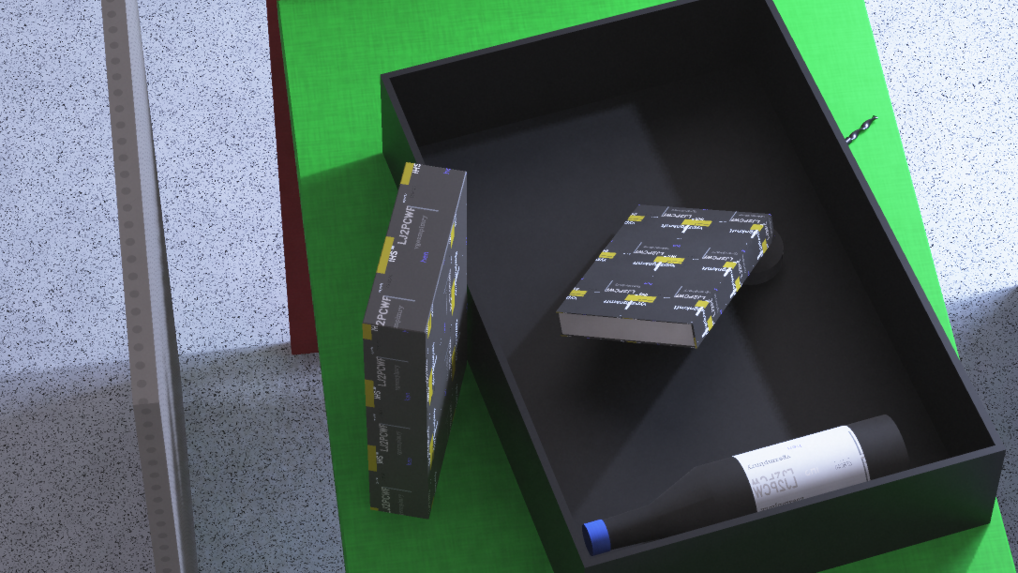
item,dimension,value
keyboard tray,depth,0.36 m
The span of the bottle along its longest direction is 0.31 m.
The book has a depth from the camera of 3.2 m.
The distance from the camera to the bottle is 3.07 m.
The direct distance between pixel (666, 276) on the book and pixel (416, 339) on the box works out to 0.37 m.
